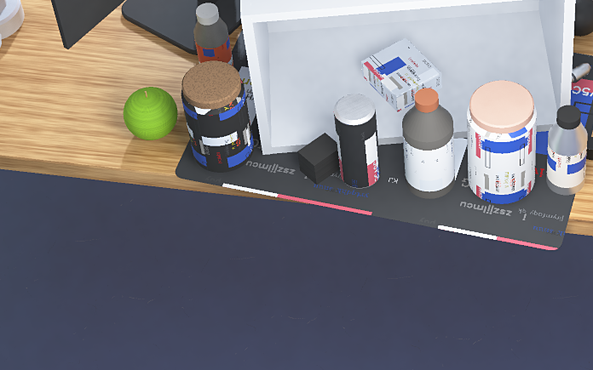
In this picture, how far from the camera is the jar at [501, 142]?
6.8 ft.
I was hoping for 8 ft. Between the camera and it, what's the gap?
6.8 ft.
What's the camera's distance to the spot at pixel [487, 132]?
6.8 ft.
